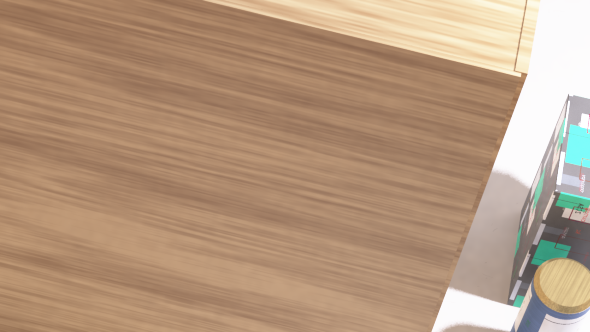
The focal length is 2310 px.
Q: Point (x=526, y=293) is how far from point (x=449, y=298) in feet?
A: 0.4 ft
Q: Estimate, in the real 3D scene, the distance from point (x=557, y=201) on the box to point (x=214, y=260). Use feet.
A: 1.1 ft
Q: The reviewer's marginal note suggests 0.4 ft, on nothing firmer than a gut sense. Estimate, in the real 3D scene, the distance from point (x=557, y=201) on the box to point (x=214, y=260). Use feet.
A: 1.1 ft
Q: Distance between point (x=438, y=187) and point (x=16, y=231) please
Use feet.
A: 1.1 ft
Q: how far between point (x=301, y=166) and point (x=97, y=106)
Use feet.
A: 0.5 ft
